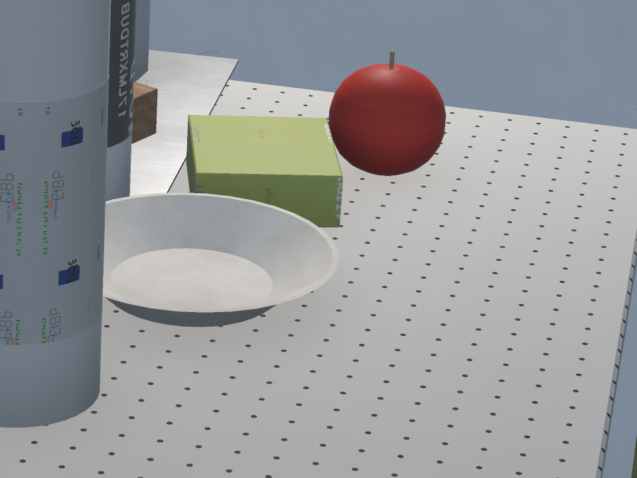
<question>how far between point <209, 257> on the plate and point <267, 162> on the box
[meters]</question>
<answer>Looks like 0.081 m.</answer>
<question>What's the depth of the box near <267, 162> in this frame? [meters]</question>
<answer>Looks like 1.273 m.</answer>
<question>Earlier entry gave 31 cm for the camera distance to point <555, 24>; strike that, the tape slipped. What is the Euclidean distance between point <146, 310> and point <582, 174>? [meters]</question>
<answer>I get 0.332 m.</answer>
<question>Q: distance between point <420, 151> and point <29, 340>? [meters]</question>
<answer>About 0.348 m, straight-line.</answer>
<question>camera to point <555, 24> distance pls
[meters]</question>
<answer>Its depth is about 1.758 m.</answer>
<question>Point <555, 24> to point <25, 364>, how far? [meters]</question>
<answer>I get 0.804 m.</answer>
